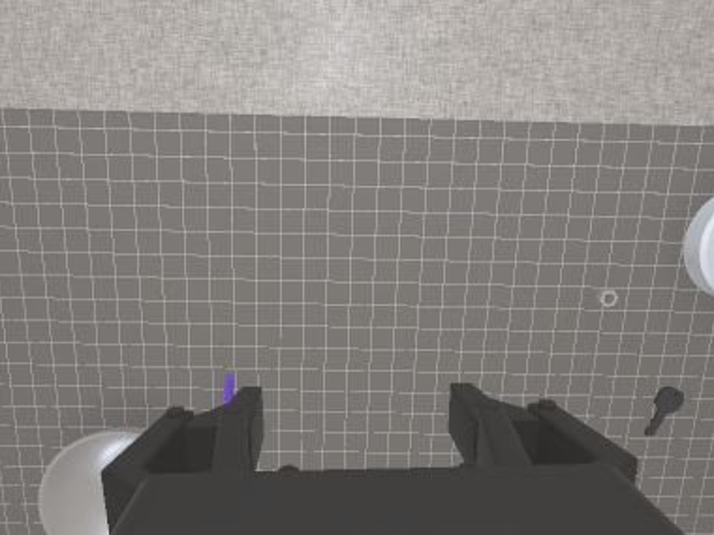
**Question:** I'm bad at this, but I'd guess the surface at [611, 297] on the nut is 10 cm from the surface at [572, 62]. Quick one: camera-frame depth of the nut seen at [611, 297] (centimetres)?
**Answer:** roughly 39.8cm

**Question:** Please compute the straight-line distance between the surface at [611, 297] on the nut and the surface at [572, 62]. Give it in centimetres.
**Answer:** roughly 103.4cm

